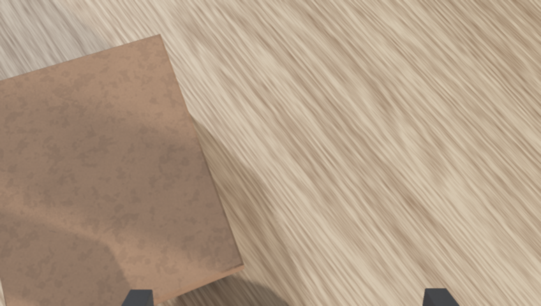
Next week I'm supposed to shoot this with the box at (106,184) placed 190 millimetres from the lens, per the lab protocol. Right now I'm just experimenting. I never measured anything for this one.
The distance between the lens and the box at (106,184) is 146 millimetres.
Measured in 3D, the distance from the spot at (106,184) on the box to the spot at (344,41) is 183 millimetres.
